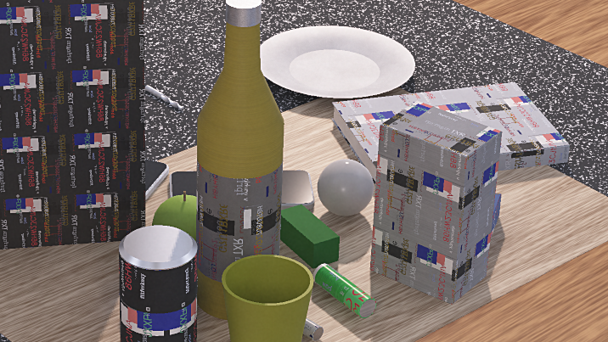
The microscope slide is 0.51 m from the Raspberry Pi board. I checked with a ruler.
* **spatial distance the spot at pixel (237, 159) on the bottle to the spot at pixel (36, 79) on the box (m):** 0.22
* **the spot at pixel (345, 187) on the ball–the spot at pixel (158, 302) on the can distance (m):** 0.32
